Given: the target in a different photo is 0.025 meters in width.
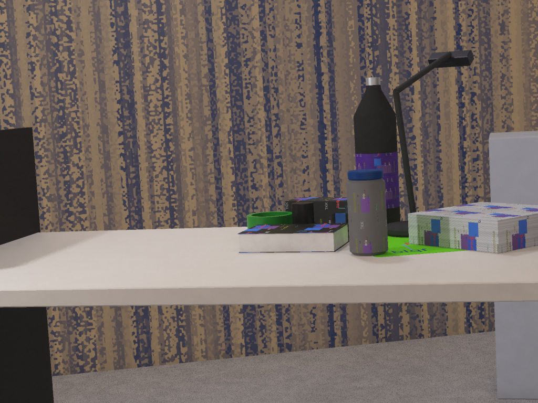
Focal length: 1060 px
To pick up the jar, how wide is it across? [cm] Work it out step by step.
Depth ≈ 184.3 cm
Endpoints: (347, 213), (386, 211)
Size in pixels = √((386 - 347)² + (213 - 211)²) = 39 px
Actual size = depth · size in pixels / focal length = 184.3 · 39 / 1060 = 6.8 cm
